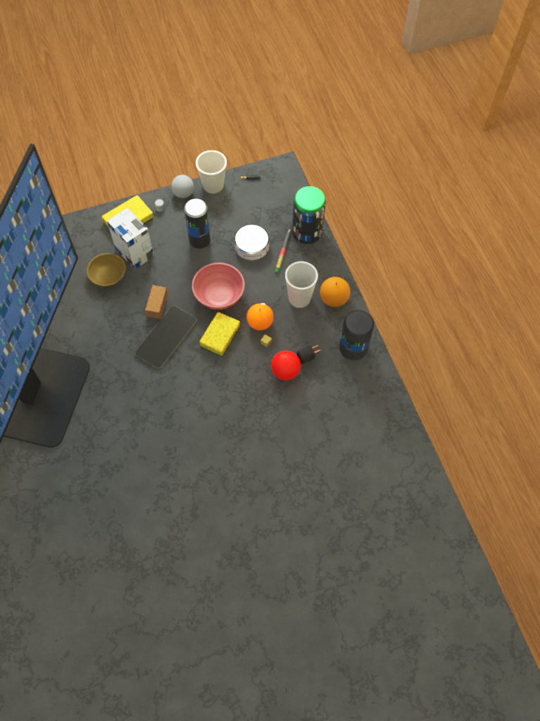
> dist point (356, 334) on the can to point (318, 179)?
It comes to 4.3 ft.
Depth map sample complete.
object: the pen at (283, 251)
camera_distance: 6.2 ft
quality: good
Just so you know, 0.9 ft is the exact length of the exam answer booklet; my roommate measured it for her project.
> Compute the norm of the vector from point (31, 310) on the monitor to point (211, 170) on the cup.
It comes to 2.1 ft.
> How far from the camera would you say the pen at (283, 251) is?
It's 6.2 ft away.
